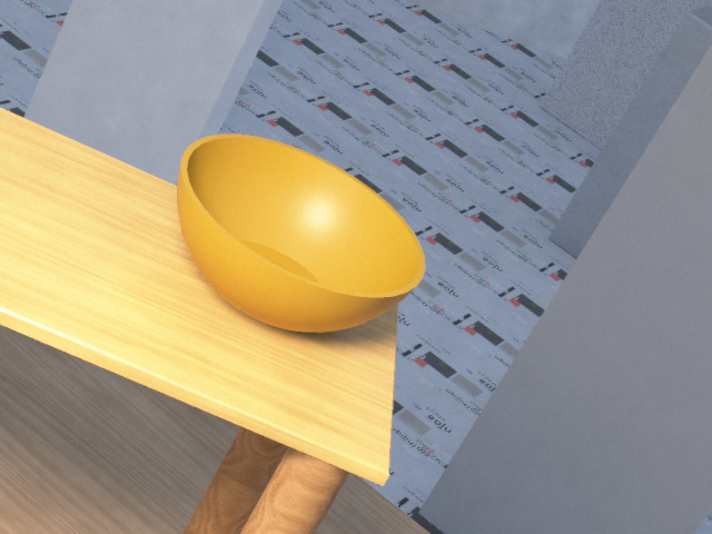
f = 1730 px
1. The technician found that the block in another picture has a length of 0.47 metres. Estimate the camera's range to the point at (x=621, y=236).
Roughly 2.127 metres
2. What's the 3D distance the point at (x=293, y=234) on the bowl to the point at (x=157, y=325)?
Roughly 0.116 metres
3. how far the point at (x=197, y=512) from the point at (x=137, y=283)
Roughly 0.201 metres
